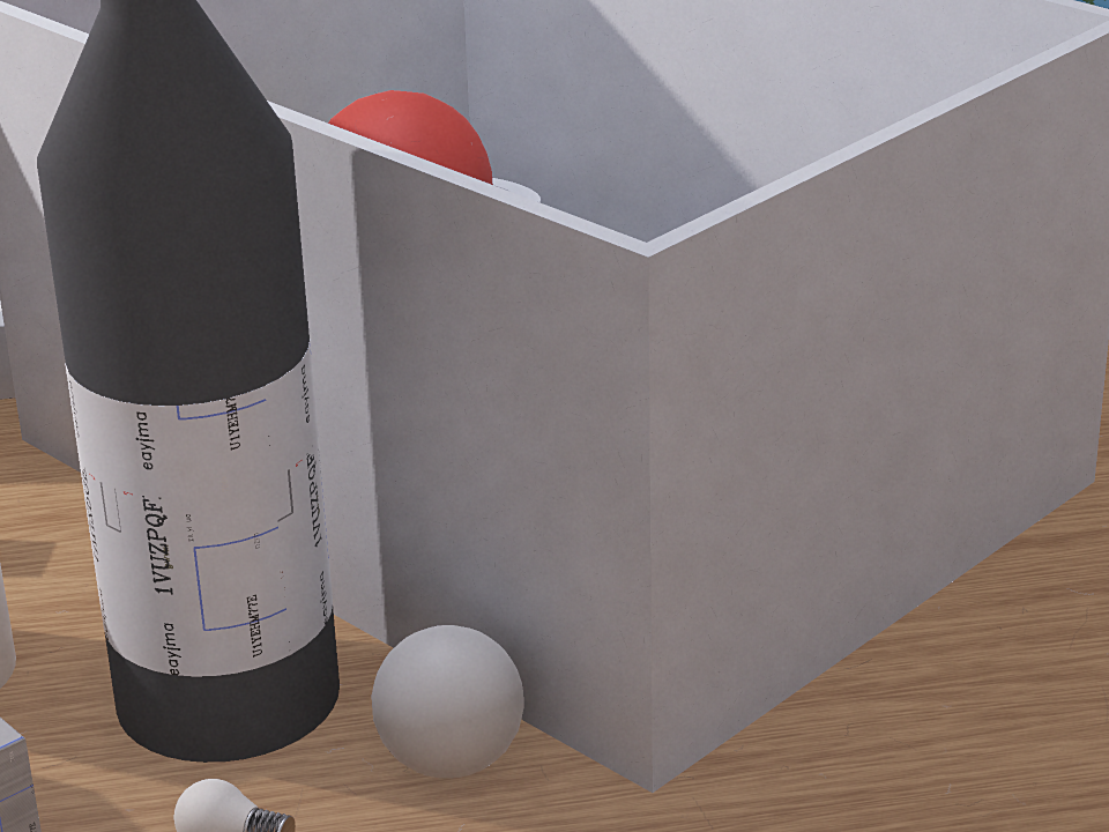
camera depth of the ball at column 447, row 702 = 85.1 cm
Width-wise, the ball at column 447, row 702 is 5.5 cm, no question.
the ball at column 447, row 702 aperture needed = 5.5 cm
